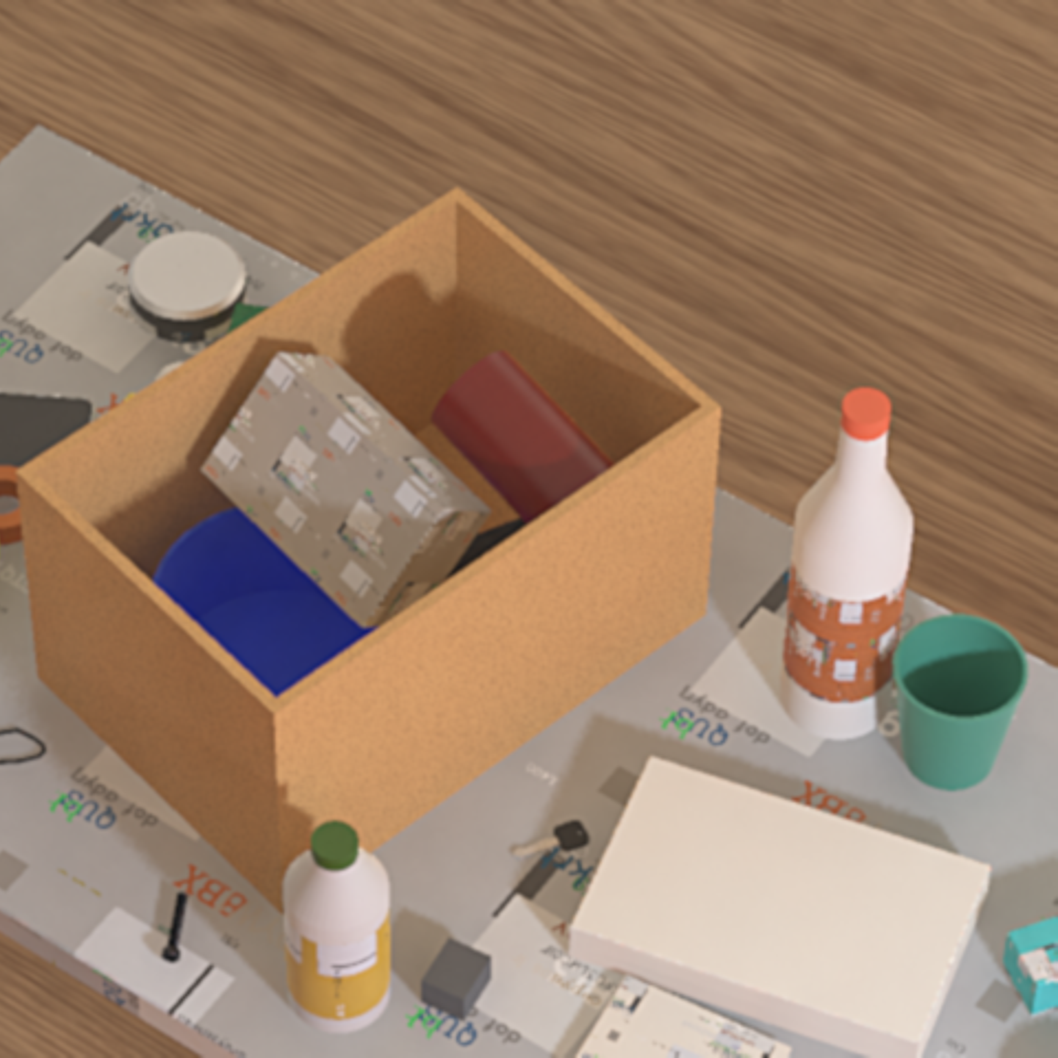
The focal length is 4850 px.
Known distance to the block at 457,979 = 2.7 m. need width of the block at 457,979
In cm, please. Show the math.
Depth = 270.0 cm (given)
Opposite edges: (432, 965), (479, 993)
Span in pixels = sqrt((479 - 432)^2 + (993 - 965)^2) = 55 px
True span = depth * span in pixels / focal length = 270.0 * 55 / 4850 = 3.1 cm
